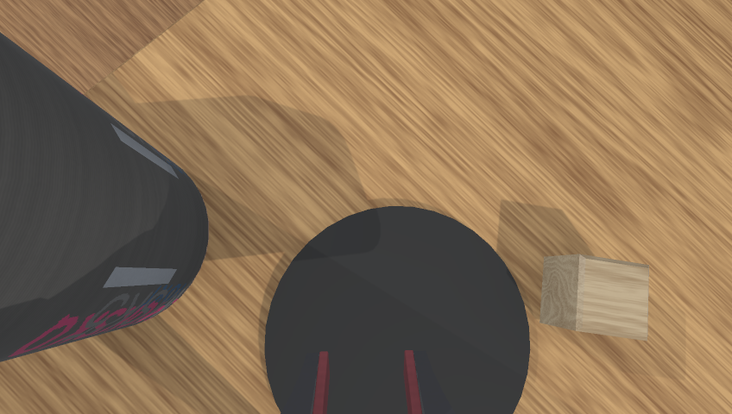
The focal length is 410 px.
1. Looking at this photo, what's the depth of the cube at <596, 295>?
~14 centimetres.
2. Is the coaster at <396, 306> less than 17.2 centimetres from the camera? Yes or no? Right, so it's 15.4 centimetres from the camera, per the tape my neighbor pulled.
Yes.
